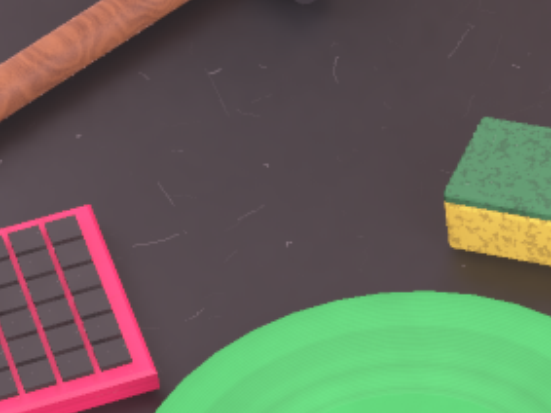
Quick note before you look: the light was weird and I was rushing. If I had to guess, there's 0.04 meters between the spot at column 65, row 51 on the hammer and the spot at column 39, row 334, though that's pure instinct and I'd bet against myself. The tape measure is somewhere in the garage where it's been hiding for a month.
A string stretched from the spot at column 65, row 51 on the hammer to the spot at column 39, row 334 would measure 0.2 meters.
